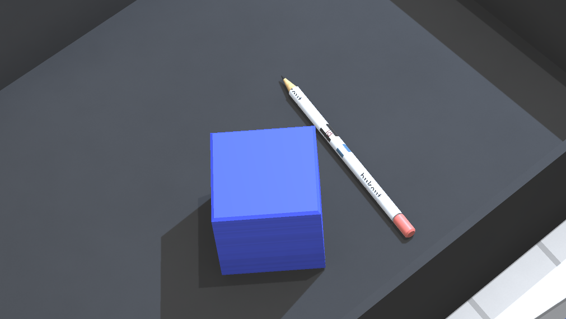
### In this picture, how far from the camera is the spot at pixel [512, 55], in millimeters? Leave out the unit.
923

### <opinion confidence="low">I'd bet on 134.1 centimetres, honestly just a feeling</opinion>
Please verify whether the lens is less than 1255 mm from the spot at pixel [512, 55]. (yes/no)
yes

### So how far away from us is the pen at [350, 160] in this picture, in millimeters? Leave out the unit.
879

